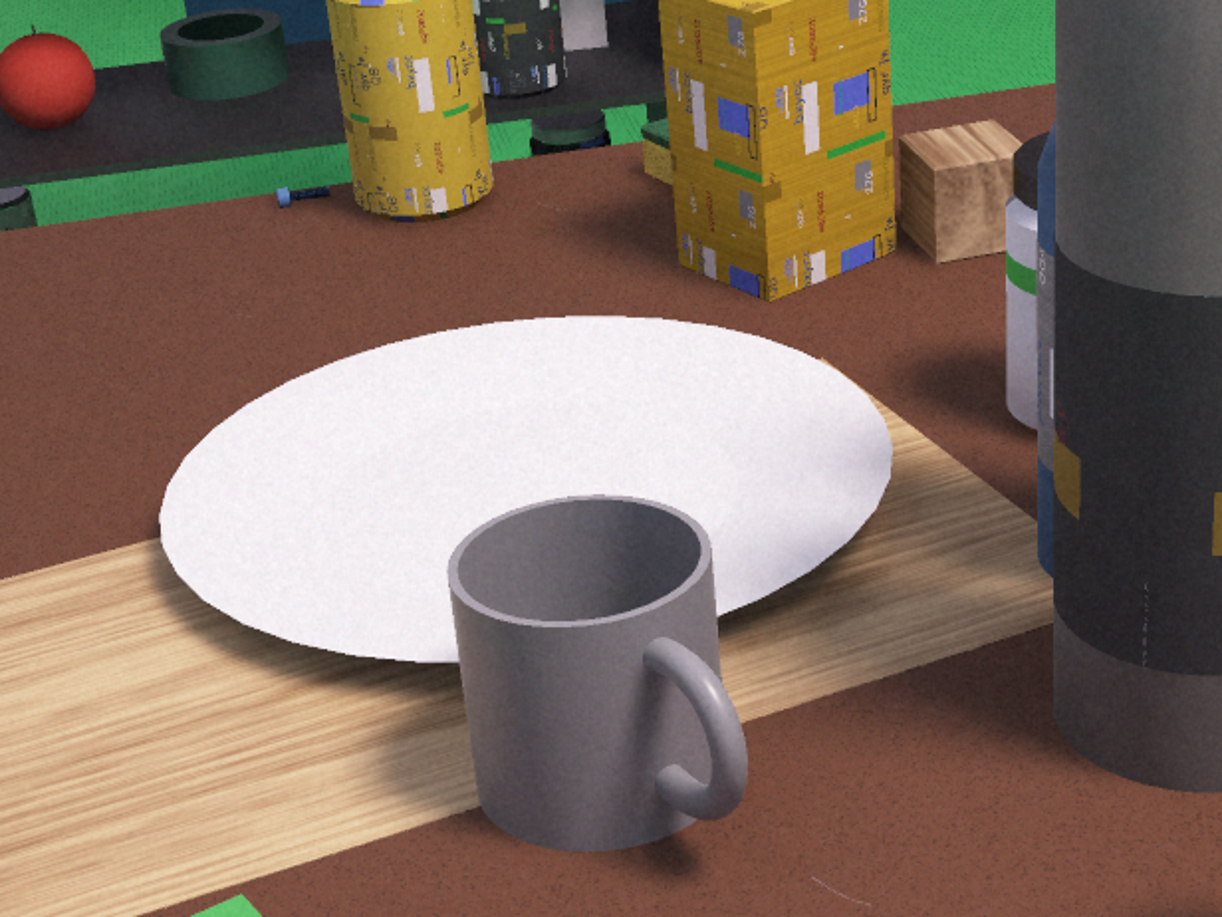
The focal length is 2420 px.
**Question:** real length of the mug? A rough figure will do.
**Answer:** 11 cm

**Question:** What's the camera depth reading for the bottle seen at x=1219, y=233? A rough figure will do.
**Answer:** 61 cm

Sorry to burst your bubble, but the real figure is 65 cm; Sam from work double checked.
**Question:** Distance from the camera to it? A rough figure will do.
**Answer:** 65 cm

